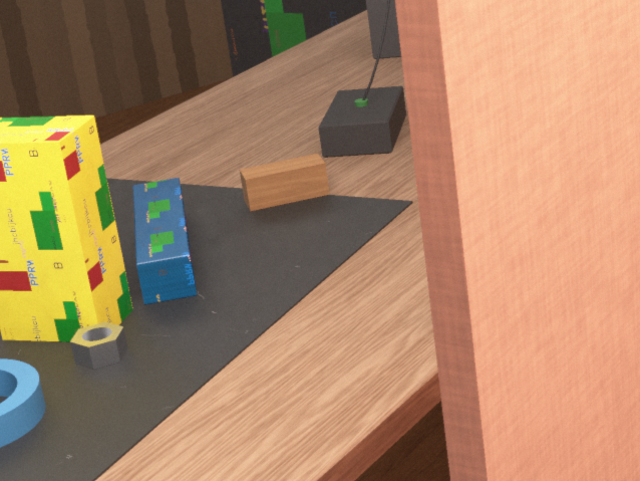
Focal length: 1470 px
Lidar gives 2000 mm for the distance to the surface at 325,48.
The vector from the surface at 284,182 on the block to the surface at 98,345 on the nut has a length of 347 mm.
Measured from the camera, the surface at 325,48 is 2000 mm away.
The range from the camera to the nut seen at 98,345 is 1181 mm.
